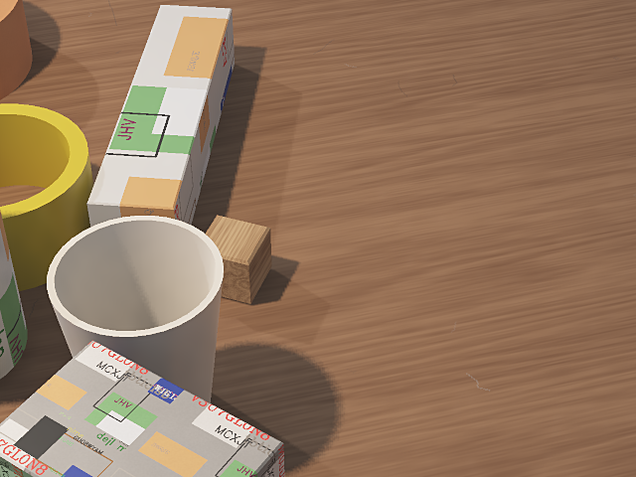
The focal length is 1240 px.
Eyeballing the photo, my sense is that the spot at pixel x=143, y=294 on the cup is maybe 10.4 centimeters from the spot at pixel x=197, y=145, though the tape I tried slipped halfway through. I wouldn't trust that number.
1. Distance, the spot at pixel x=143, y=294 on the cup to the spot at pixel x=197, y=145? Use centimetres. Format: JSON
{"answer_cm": 13.1}
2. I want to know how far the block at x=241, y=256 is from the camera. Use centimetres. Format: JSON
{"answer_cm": 59.1}
